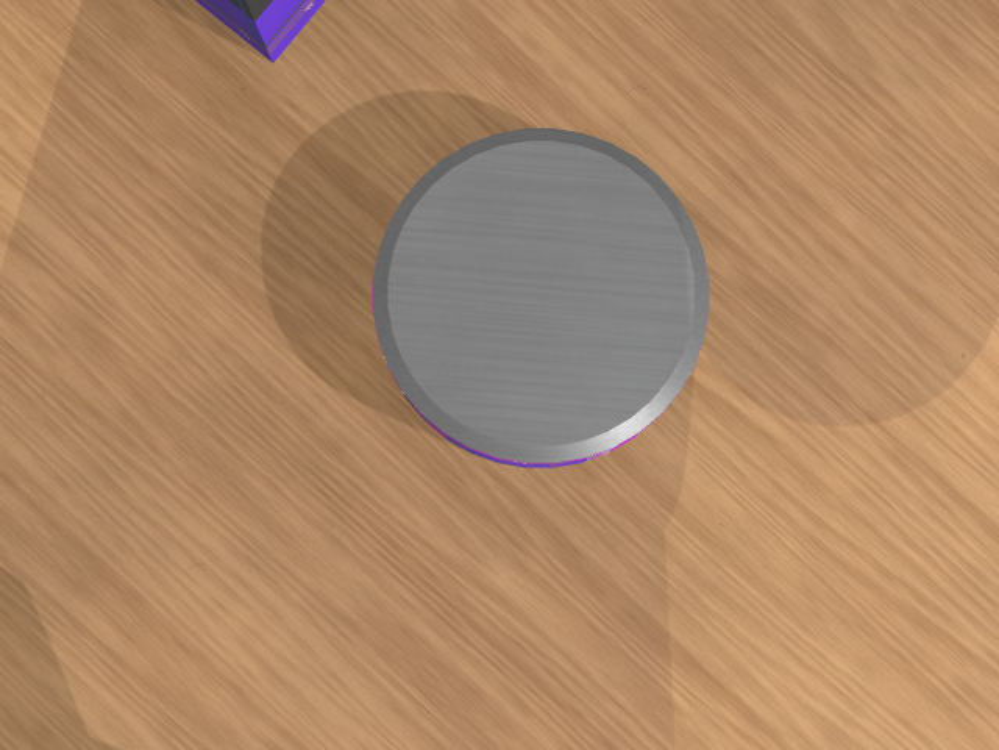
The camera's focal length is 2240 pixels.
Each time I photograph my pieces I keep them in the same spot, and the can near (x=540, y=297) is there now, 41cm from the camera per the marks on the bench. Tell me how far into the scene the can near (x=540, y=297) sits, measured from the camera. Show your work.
Distance from the camera = 41.0 cm (from the question)
There's nothing to calculate: the depth is 41.0 cm.
